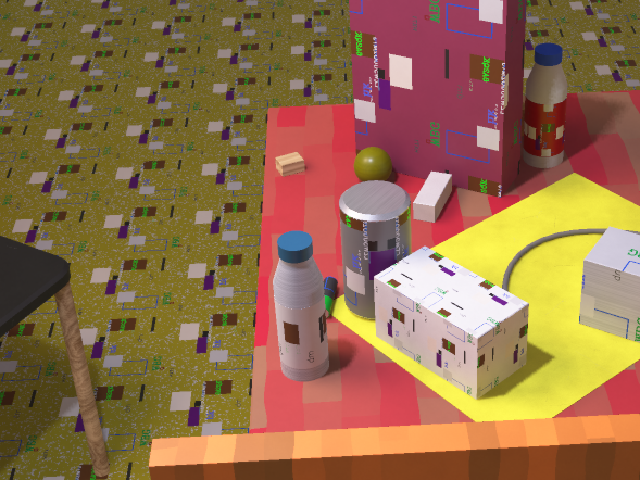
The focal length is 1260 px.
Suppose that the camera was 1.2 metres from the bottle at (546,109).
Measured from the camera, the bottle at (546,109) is 1.2 metres away.
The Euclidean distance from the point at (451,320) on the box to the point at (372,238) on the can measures 0.101 metres.
